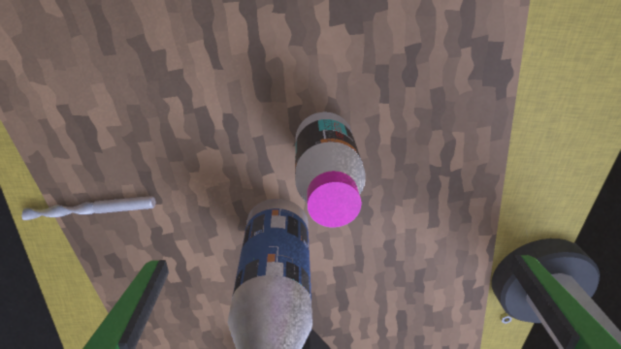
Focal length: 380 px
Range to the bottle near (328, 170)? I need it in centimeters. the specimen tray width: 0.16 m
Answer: 21.5 centimetres
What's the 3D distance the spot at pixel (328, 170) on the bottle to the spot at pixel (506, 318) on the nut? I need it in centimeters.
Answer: 30.9 centimetres
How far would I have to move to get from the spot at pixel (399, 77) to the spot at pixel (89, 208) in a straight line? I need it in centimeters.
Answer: 26.4 centimetres
